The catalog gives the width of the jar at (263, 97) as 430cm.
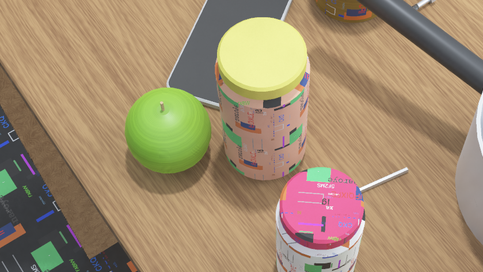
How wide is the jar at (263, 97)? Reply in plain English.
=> 430cm can't be right. It looks like about 6.7cm.
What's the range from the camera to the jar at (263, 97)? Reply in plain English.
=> It's roughly 57.9cm from the lens.
